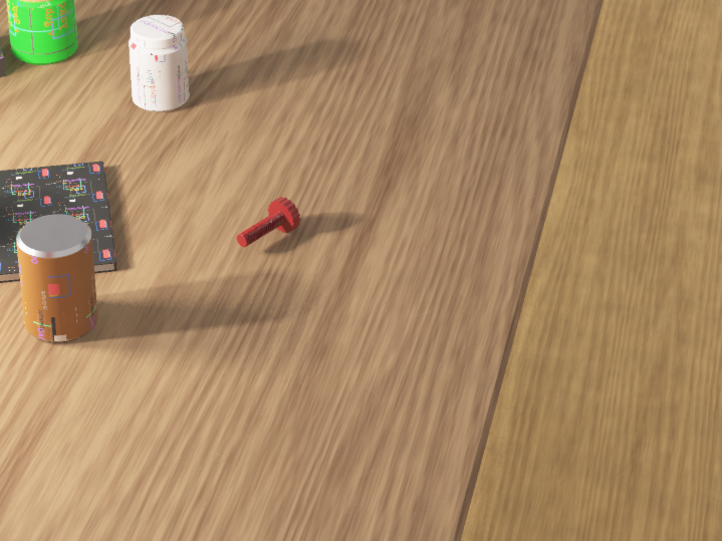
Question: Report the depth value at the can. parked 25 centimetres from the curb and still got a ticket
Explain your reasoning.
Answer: Real size ~ 7.2 cm
Endpoints: (20, 281), (93, 275)
Size in the image = sqrt((93 - 20)**2 + (281 - 275)**2) = 73 px
Focal length ~ 1930 px
Depth = focal length * real size / size in the image = 1930 * 7.2 / 73 = 190.4 cm
